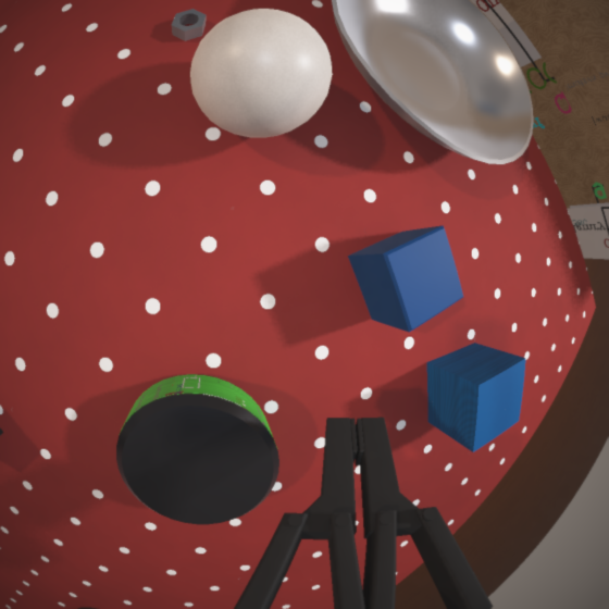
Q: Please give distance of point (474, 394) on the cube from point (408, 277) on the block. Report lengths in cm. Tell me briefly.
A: Around 8.6 centimeters.
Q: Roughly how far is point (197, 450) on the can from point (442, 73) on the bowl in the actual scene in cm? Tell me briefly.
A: Estimated: 30.2 centimeters.
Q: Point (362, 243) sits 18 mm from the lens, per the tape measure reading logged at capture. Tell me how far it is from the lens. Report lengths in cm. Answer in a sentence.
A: It looks closer to 17.7 centimeters, so I'd double-check that 18 mm.
